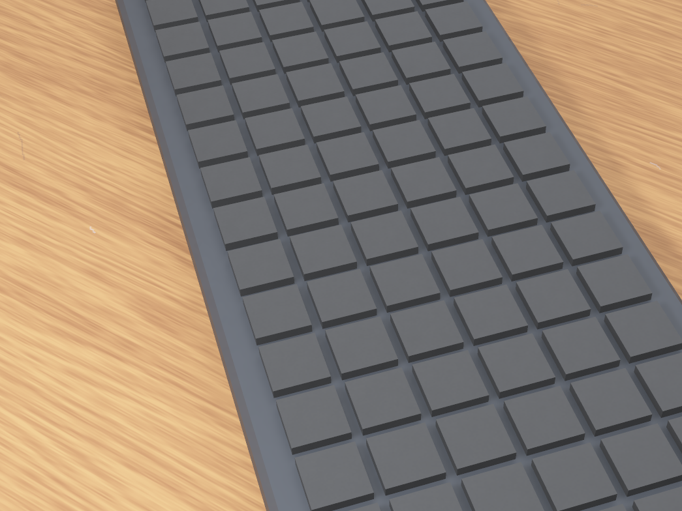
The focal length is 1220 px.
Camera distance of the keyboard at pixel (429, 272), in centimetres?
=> 35.1 cm
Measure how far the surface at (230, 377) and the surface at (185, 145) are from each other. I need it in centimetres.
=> 9.6 cm
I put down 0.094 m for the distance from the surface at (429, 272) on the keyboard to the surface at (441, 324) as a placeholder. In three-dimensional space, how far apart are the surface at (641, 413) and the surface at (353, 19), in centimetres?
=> 19 cm
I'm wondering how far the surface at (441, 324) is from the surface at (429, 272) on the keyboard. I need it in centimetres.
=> 2 cm
